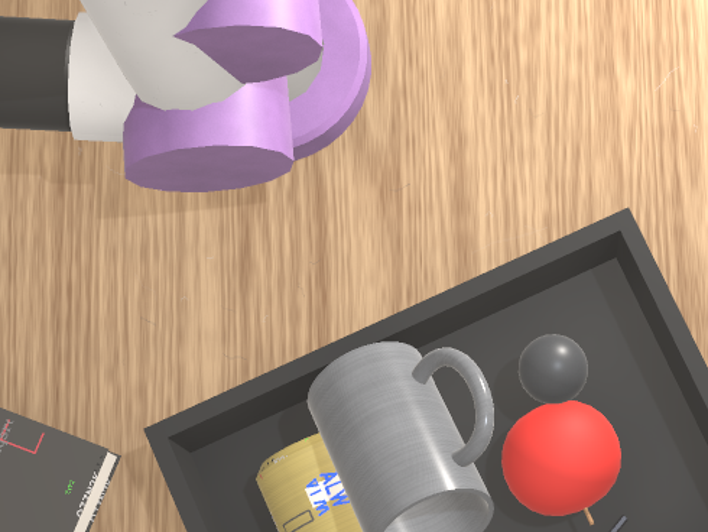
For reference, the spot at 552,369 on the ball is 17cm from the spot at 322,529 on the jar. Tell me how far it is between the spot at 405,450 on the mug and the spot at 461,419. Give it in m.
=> 0.152 metres
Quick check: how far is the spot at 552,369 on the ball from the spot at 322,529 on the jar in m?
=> It comes to 0.17 metres.
